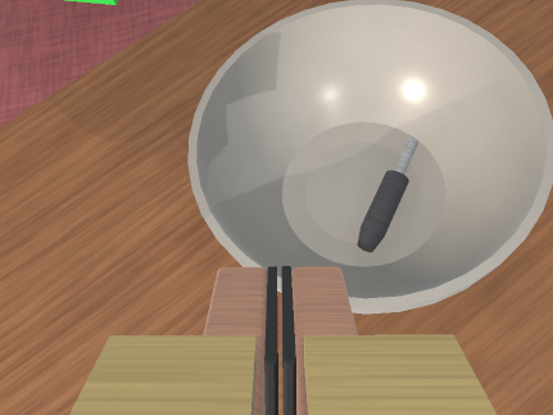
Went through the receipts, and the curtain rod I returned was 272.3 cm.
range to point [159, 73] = 26.3 cm
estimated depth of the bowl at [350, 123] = 23 cm
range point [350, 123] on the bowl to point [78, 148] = 12.5 cm
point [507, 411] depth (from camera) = 18.2 cm
